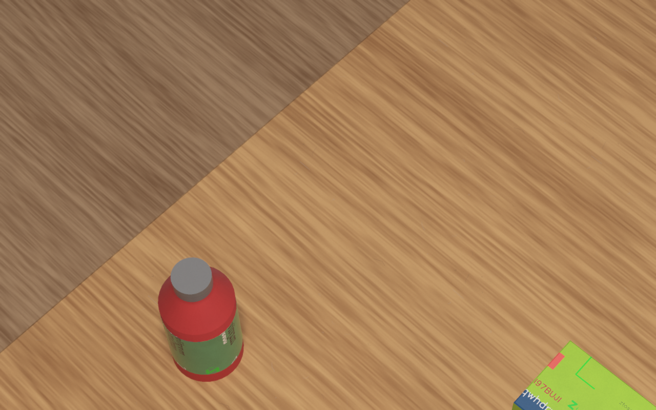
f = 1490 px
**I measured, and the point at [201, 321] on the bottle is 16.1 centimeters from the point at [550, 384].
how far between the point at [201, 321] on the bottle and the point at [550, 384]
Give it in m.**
I get 0.161 m.

